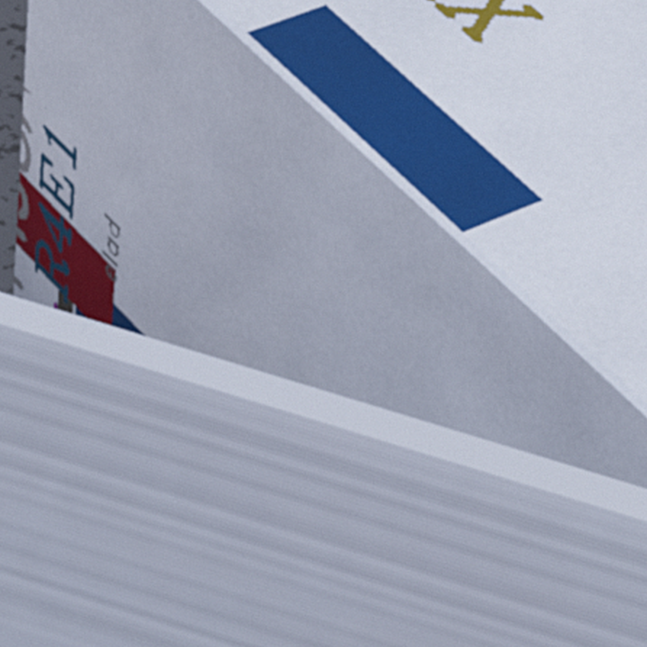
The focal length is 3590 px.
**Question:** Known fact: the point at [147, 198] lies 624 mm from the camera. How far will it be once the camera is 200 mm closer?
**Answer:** 424 mm

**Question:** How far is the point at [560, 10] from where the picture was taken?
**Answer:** 592 mm

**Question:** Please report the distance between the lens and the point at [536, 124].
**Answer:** 568 mm

